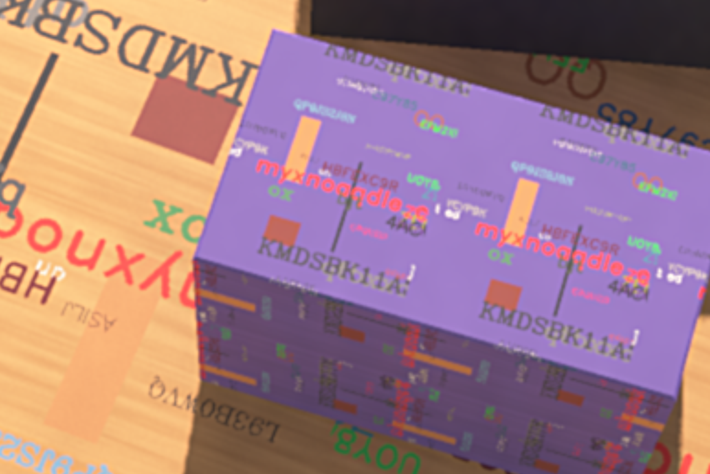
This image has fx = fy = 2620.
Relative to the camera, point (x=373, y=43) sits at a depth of 28.5 inches.
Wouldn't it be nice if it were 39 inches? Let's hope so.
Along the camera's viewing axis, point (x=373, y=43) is 28.5 inches out.
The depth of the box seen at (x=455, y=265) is 23.9 inches.
